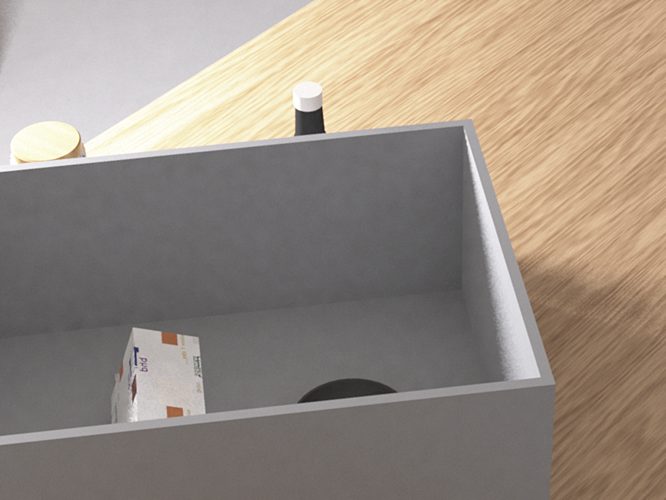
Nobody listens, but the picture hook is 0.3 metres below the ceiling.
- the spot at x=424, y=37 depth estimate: 2.4 metres
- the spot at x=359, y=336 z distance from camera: 1.9 metres
